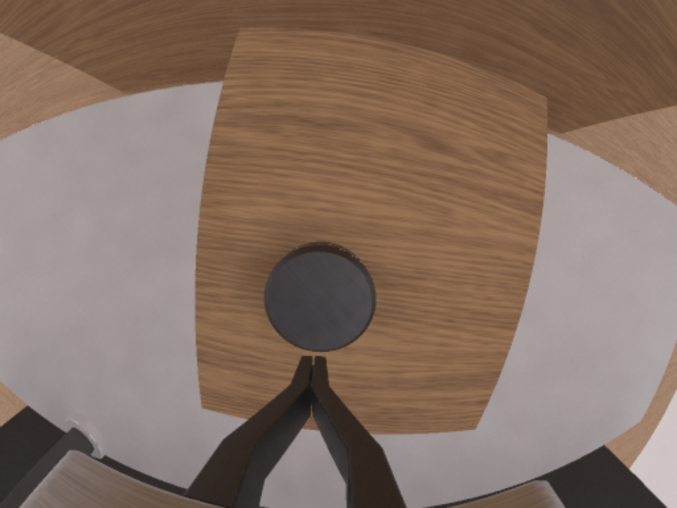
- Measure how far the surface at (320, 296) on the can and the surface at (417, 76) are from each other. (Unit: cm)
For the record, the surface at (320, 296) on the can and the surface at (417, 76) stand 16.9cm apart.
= 16.9
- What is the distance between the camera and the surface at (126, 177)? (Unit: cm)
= 17.2
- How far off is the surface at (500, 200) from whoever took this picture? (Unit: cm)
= 18.4
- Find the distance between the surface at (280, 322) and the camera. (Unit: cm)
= 16.3
